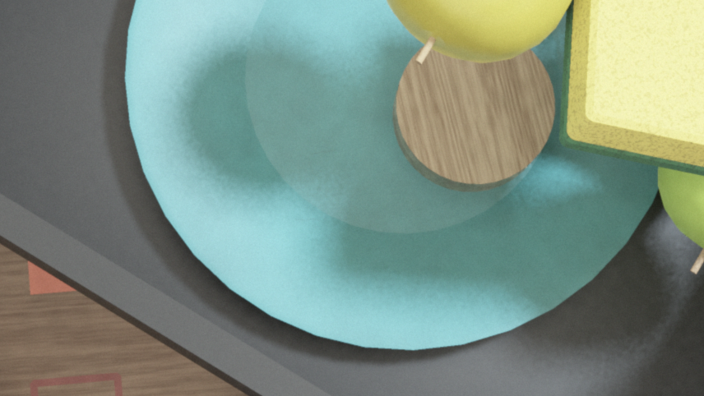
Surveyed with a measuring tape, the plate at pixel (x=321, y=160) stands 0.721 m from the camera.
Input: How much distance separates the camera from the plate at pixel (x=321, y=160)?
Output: 0.721 m
